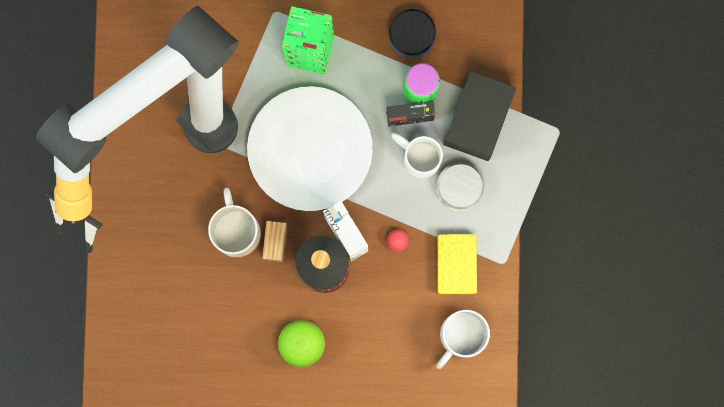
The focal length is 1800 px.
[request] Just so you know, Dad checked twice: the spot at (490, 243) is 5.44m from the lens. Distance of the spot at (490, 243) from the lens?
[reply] 5.44m
